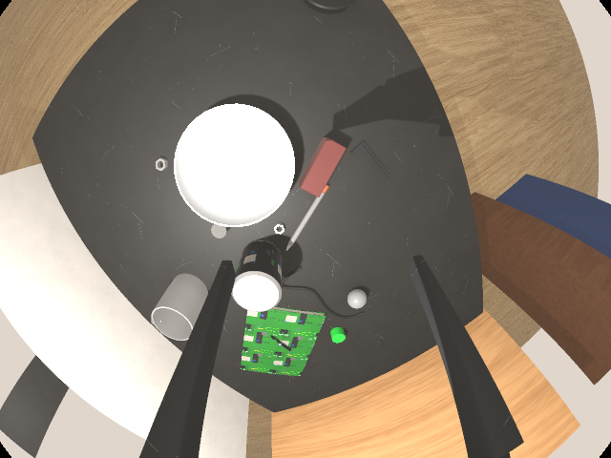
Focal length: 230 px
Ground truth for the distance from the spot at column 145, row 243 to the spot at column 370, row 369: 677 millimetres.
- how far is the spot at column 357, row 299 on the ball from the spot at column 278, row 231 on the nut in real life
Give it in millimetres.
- 201 millimetres
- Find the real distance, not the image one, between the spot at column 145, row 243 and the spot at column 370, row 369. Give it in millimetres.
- 677 millimetres
